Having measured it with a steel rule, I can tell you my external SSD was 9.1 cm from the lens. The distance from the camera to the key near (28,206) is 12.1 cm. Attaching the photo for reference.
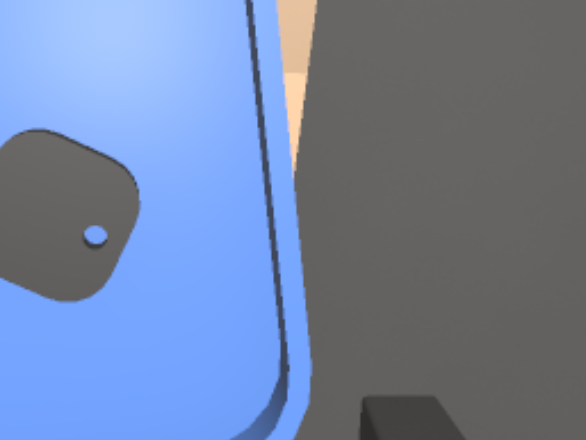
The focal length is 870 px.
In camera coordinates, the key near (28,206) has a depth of 12.1 cm.
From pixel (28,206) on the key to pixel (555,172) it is 8 cm.
